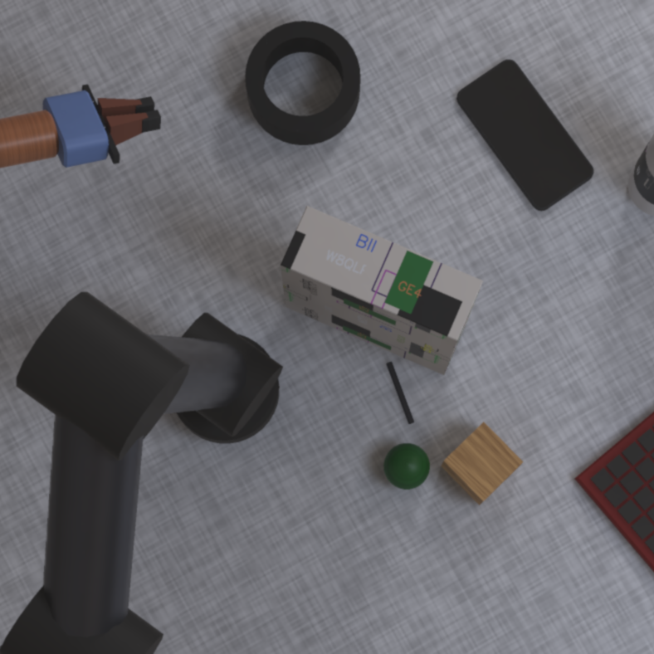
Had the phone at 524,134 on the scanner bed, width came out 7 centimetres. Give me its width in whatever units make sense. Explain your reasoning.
Physical span = 7.0 cm, as given
Answer: 7.0 cm
